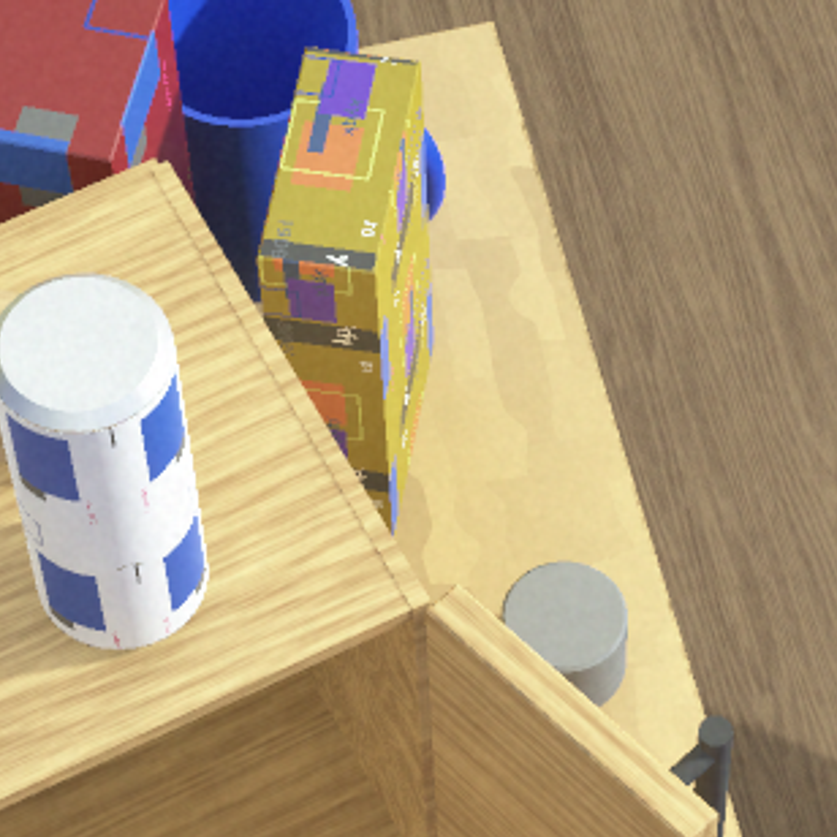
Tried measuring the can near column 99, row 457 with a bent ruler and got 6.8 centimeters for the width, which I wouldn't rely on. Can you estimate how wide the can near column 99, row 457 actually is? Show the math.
Depth: about 112.9 cm
Endpoints: (13, 476), (190, 446)
Apparent span = sqrt((190 - 13)^2 + (476 - 446)^2) = 180 px
Focal length: about 3920 px
Actual span = depth * apparent span / focal length = 112.9 * 180 / 3920 = 5.2 cm
